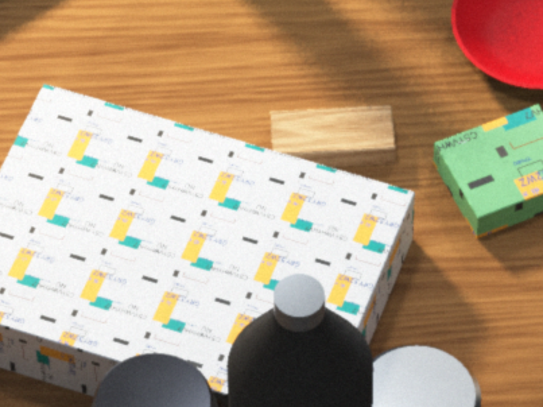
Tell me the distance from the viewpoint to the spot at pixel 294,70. 2.44 m
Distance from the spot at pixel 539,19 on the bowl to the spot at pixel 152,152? 0.32 m
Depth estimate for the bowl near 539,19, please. 2.45 m
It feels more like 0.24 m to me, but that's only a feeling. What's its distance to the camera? 2.45 m
